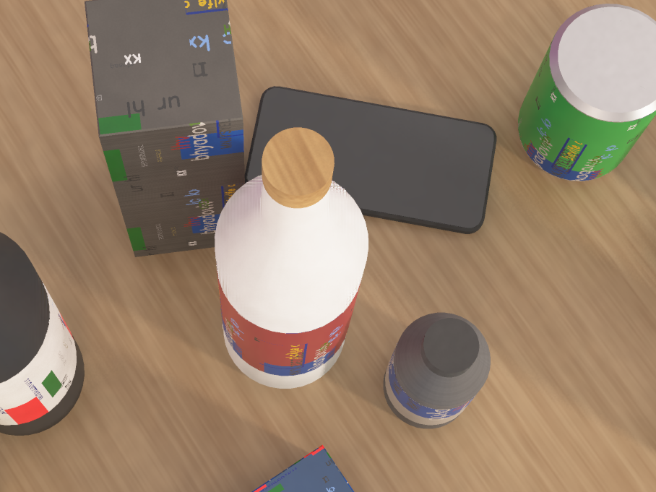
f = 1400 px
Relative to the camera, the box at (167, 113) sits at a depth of 67.8 cm.
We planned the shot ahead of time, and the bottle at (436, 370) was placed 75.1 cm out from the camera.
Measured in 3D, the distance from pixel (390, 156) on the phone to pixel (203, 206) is 15.1 cm.
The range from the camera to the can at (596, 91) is 80.1 cm.
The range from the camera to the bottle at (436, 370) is 75.1 cm.
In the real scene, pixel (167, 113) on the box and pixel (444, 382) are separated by 21.6 cm, point to point.
